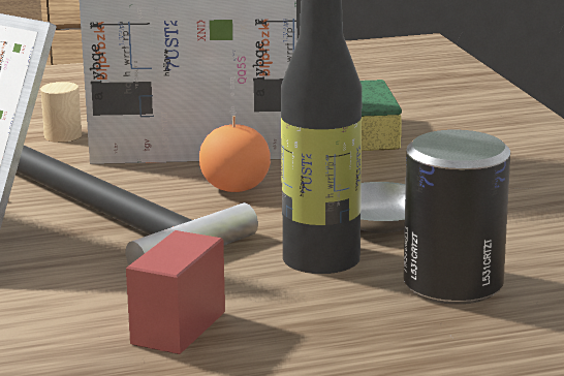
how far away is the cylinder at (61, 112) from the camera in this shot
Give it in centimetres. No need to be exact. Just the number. 132
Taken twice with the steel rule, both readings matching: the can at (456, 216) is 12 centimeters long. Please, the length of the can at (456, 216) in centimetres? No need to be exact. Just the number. 12
